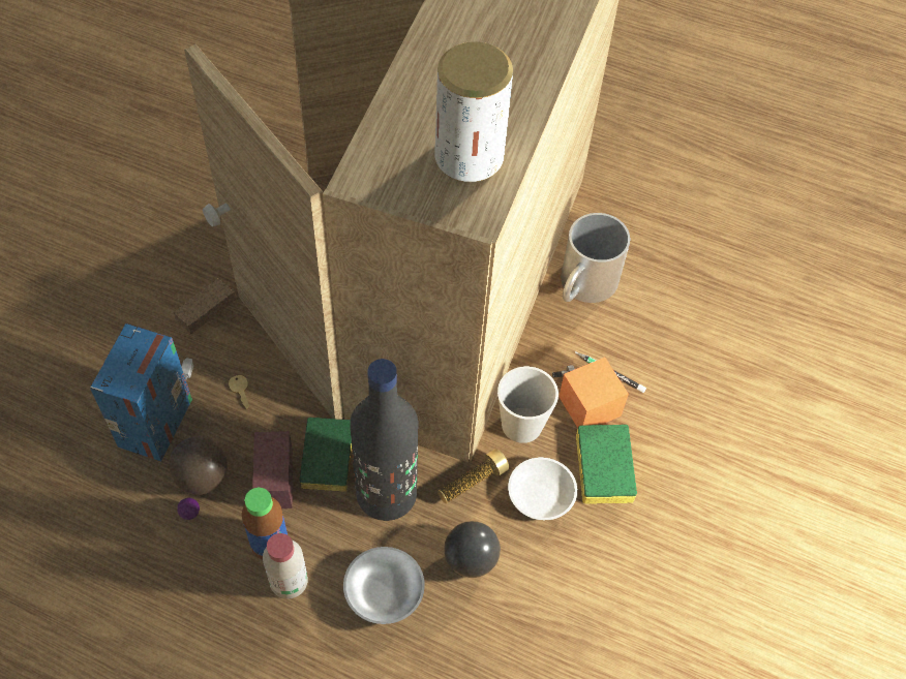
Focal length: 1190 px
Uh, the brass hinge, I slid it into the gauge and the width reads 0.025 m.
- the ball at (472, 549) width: 0.06 m
